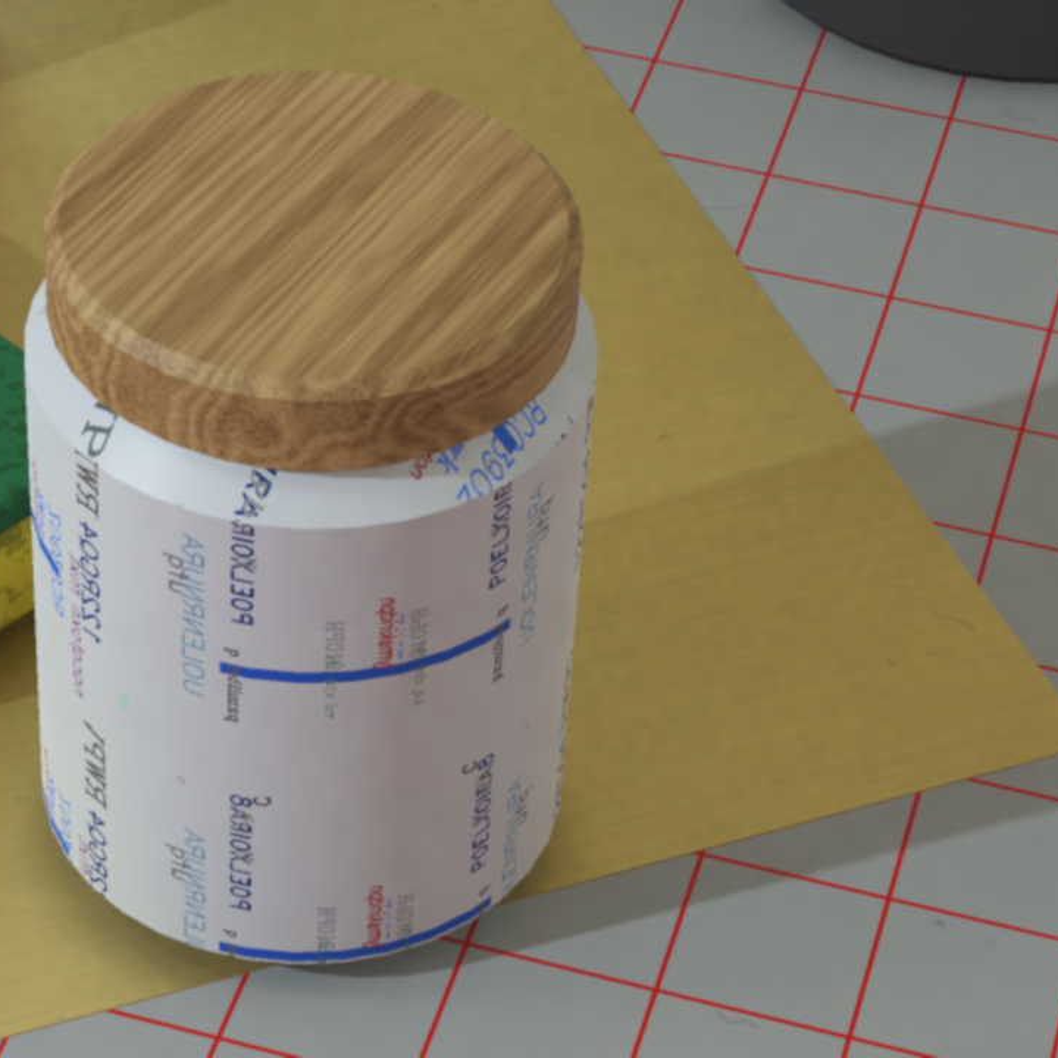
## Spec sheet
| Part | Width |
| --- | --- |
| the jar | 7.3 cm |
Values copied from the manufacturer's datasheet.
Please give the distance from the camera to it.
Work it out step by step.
Physical span = 7.3 cm (given)
Edge pixels: (31, 517), (582, 517)
Span in the image = 582 - 31 = 551 px
Focal length: about 3890 px
Depth = focal length * physical span / span in the image = 3890 * 7.3 / 551 = 51.5 cm
